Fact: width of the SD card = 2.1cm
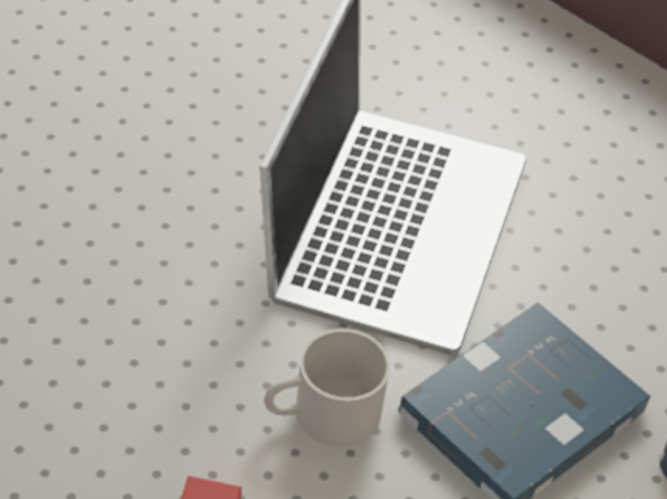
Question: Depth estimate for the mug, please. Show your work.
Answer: Real size ~ 9.8 cm
Opposite edges: (299, 361), (380, 411)
Apparent size = sqrt((380 - 299)**2 + (411 - 361)**2) = 95 px
Focal length ~ 1440 px
Distance from the camera = focal length * real size / apparent size = 1440 * 9.8 / 95 = 148.5 cm
